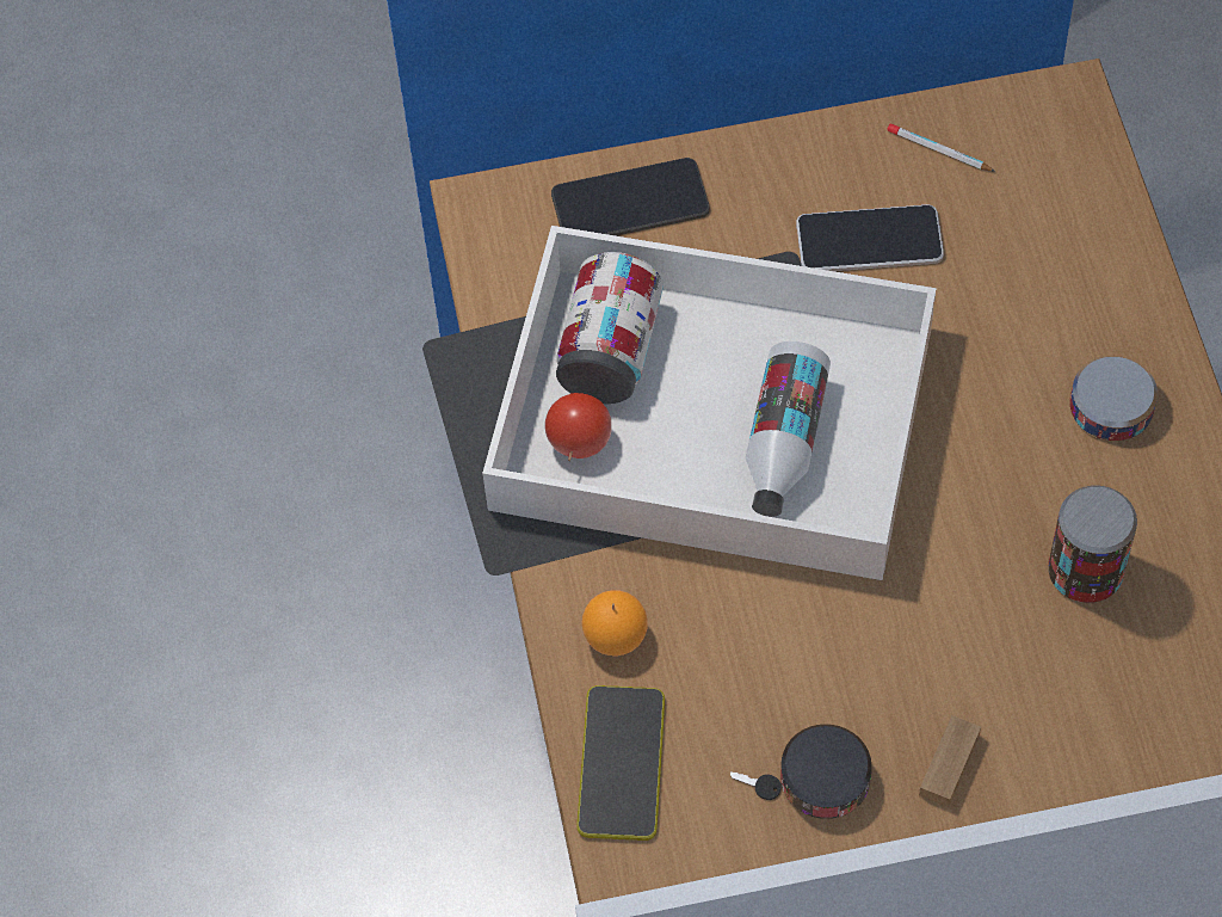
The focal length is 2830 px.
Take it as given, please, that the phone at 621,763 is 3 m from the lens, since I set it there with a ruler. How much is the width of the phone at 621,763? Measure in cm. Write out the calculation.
Distance from the camera = 300.0 cm, as given
Opposite edges: (583, 760), (660, 765)
Size in the image = √((660 − 583)² + (765 − 760)²) = 77 px
True size = distance from the camera × size in the image ÷ focal length = 300.0 × 77 ÷ 2830 = 8.2 cm
